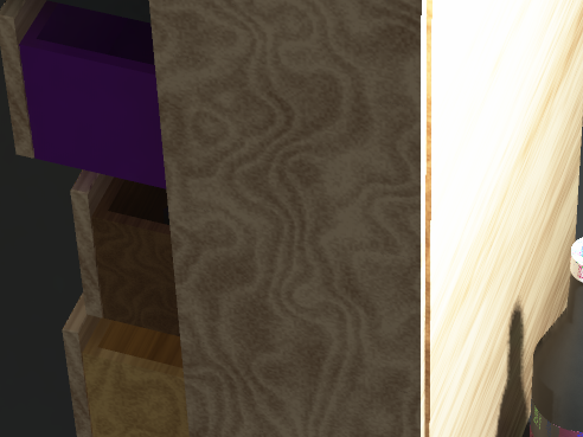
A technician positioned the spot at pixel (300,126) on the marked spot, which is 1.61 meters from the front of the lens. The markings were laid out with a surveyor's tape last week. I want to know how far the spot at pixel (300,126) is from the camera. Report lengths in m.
1.61 meters
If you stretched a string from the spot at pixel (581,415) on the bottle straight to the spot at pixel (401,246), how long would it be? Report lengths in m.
approx. 0.35 meters
